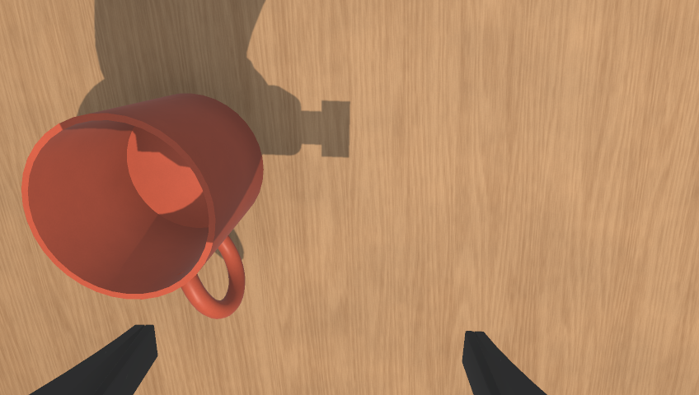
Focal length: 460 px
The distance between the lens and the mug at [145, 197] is 0.3 m.
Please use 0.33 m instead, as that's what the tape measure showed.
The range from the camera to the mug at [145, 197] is 0.33 m.
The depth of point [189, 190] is 0.33 m.
